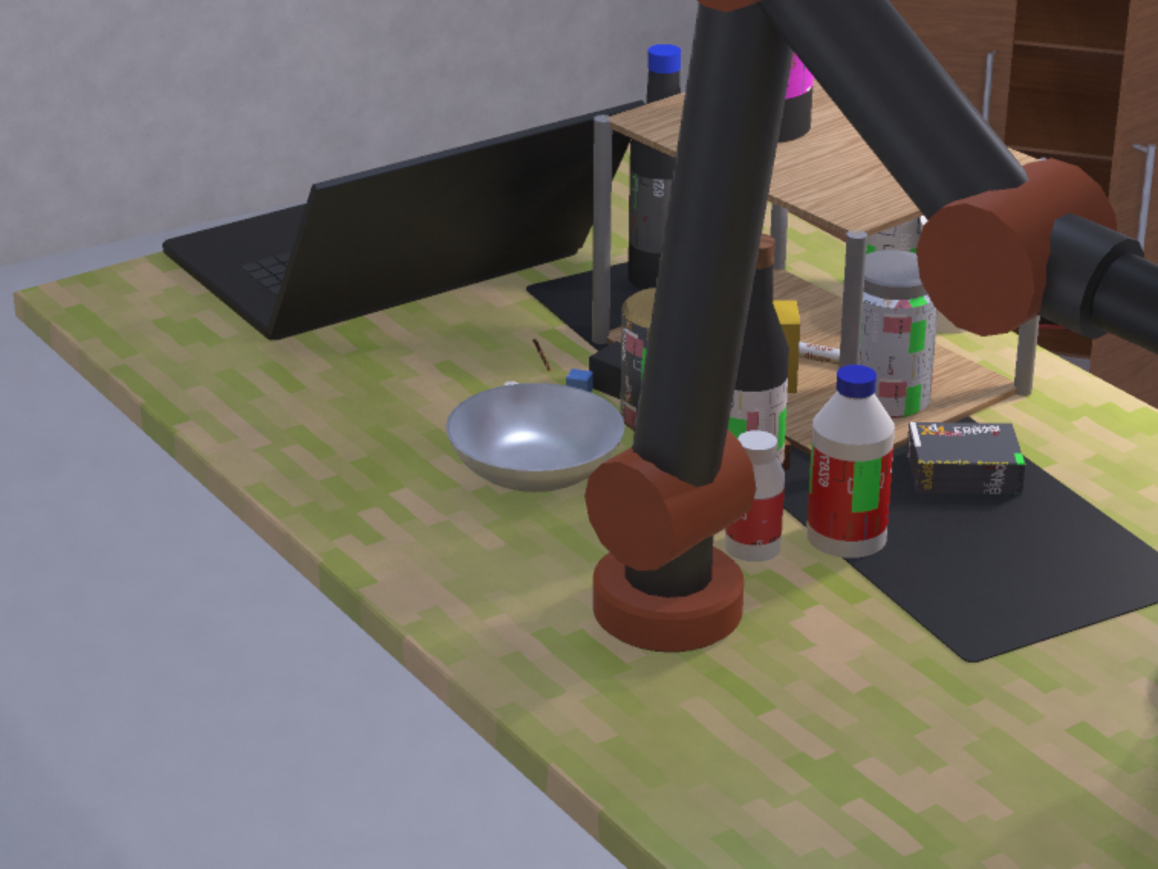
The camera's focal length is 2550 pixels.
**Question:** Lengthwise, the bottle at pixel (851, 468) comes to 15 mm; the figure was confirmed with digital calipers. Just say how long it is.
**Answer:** It looks closer to 15 cm, so I'd double-check that 15 mm.

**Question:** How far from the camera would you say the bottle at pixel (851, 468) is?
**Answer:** 194 cm

